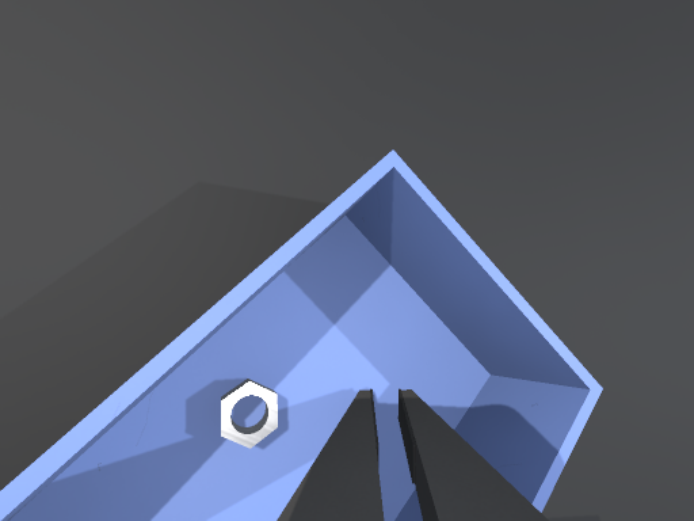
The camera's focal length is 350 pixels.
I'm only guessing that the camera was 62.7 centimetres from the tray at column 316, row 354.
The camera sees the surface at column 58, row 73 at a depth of 9.2 centimetres.
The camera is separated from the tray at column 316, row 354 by 9.6 centimetres.
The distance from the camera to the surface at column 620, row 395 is 13.3 centimetres.
